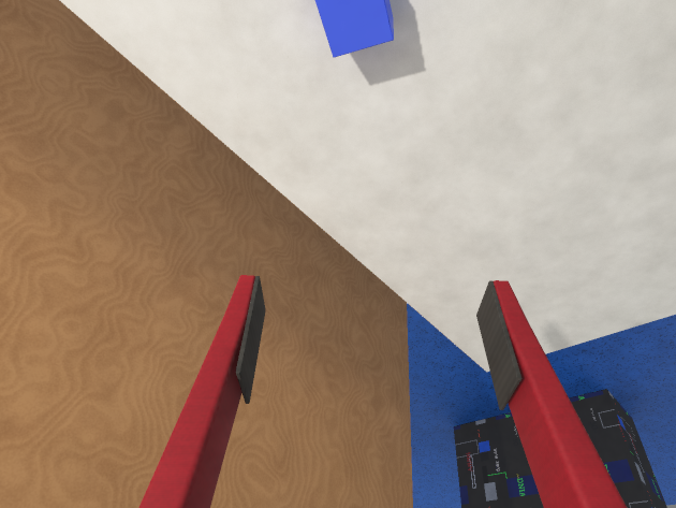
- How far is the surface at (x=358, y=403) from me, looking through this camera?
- 77.5 centimeters.
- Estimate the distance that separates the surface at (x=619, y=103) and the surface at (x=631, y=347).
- 188.6 centimeters.
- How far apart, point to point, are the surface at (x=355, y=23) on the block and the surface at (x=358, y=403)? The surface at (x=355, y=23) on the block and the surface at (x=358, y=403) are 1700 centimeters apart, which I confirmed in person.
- I think there's been a mix-up: it looks like 61.5 centimeters, not 1700 centimeters.
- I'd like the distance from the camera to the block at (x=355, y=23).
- 35.3 centimeters.
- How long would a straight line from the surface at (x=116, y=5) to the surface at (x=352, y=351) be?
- 63.1 centimeters.
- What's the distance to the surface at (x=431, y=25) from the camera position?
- 39.8 centimeters.
